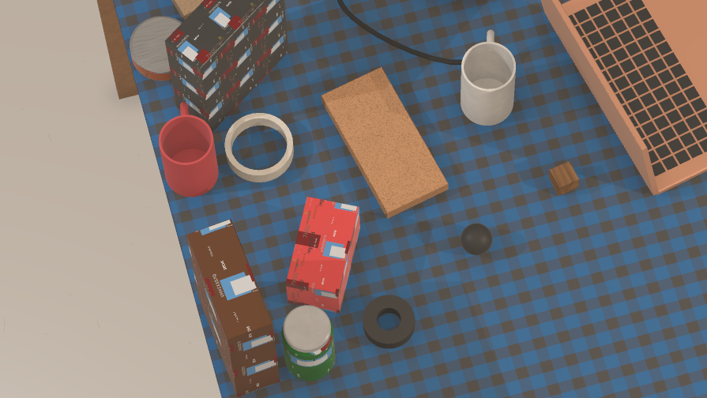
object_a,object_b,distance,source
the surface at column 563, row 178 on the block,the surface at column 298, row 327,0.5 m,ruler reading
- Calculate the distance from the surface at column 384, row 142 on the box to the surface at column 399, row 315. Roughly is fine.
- 0.3 m.
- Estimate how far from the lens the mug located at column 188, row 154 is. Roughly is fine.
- 4.8 m.
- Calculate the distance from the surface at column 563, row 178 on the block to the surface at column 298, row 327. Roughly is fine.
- 0.5 m.
